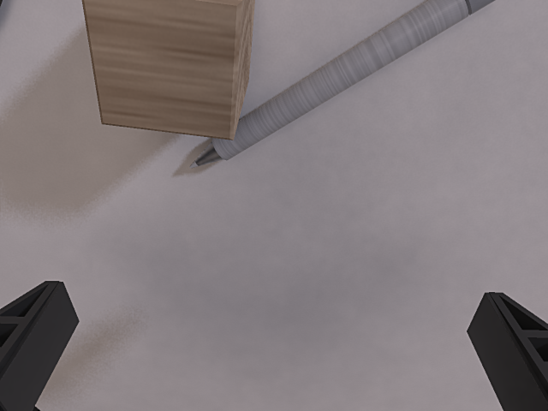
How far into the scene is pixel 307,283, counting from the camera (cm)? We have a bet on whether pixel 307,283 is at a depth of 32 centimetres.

21.9cm

